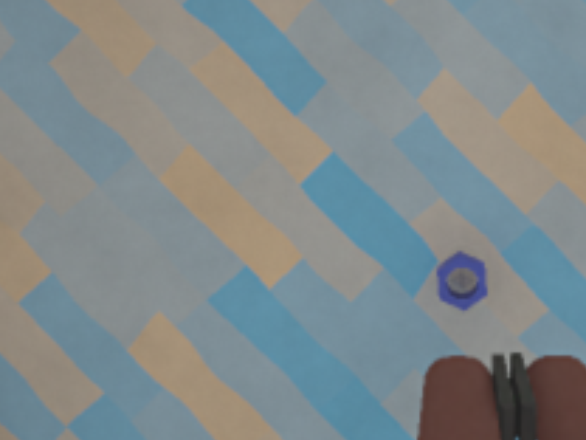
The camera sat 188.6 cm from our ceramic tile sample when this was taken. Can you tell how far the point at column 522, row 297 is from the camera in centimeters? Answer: 29.2
